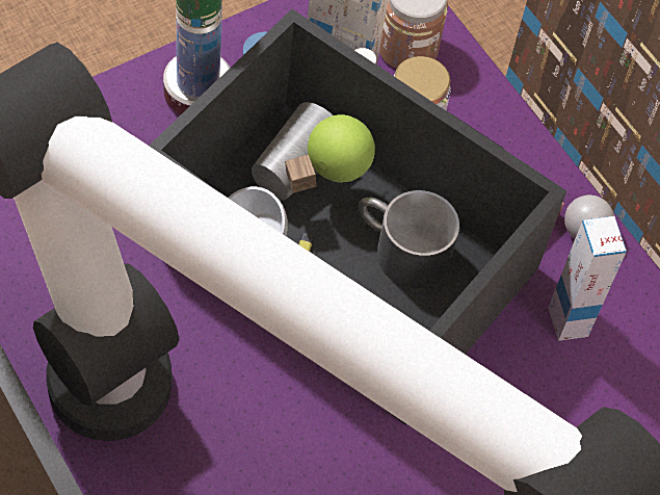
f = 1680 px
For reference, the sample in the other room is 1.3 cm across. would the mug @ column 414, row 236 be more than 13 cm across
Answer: No.
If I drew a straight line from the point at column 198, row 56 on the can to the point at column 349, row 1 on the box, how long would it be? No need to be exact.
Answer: It comes to 19 cm.
